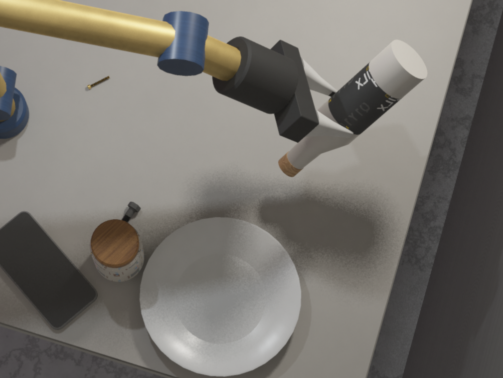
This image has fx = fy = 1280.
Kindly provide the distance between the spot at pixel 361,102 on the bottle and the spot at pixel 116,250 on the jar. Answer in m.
0.36 metres

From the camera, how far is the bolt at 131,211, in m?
1.72 metres

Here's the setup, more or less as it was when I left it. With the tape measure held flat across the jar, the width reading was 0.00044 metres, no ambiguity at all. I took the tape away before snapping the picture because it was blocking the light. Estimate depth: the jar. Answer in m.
1.63 metres

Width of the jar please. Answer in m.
It looks closer to 0.06 metres, so I'd double-check that 0.00044 metres.

